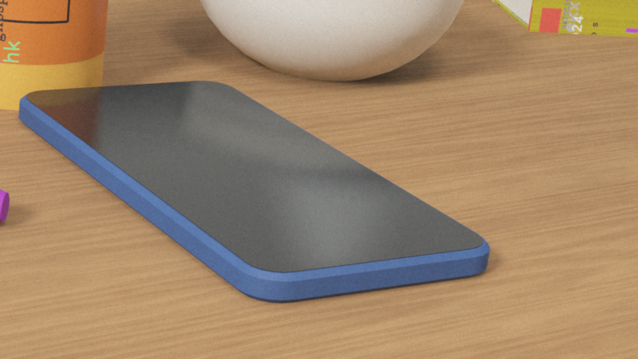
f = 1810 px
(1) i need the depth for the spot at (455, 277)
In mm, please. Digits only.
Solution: 472
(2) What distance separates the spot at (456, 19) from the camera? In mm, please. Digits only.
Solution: 751
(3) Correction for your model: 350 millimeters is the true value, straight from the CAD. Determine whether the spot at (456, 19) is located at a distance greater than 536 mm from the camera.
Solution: No
